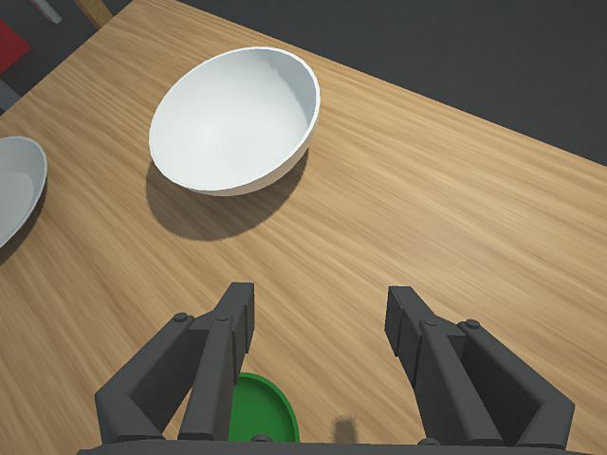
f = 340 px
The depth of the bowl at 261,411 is 24.4 centimeters.
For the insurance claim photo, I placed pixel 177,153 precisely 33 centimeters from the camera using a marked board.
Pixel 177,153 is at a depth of 33 centimeters.
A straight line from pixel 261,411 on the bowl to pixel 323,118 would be 26.9 centimeters long.
